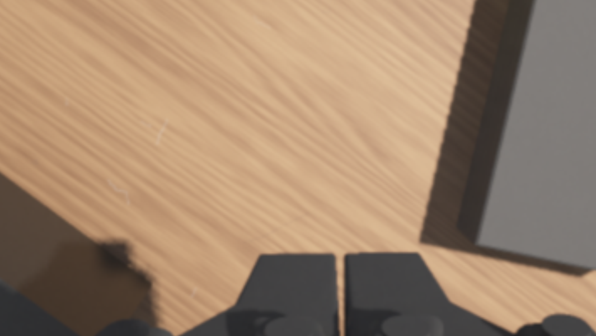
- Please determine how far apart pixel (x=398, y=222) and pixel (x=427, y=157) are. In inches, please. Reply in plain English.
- Around 0.7 in, point to point.
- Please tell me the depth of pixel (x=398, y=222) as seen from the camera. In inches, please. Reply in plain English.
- 8.5 in or so.
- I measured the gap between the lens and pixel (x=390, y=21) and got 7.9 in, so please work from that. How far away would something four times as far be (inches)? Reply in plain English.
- It works out to 31.6 in.
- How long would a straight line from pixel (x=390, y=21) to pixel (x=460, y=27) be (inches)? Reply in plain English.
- It comes to 0.7 in.
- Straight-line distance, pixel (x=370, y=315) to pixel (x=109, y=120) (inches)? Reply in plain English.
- 5.3 in
